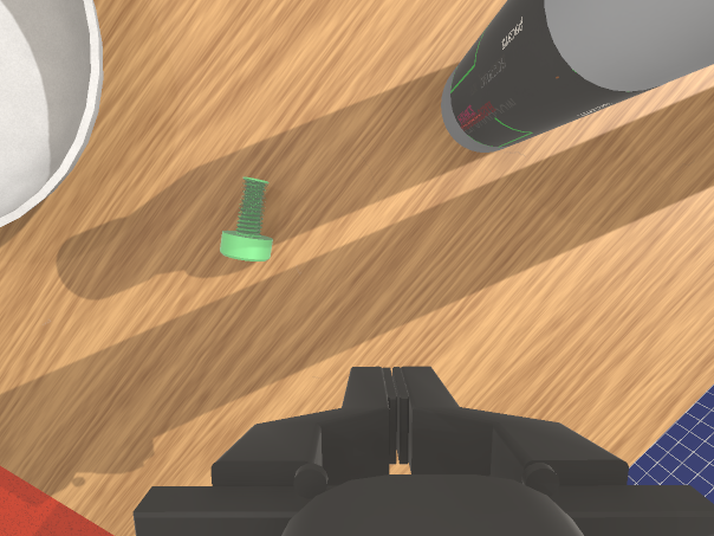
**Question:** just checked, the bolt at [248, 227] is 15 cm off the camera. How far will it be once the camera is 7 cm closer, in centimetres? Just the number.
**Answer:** 8

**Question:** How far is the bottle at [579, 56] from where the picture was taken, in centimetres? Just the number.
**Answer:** 7.6

